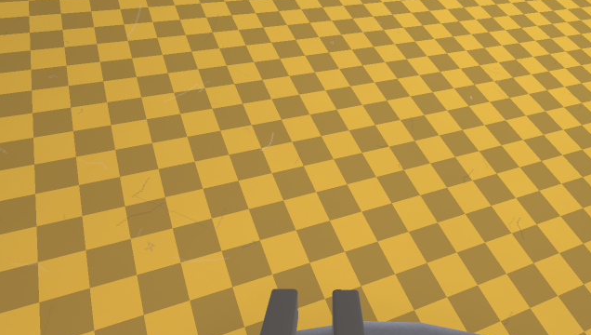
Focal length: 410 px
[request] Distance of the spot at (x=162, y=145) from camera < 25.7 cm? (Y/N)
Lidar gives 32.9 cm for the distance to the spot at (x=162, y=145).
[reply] N.
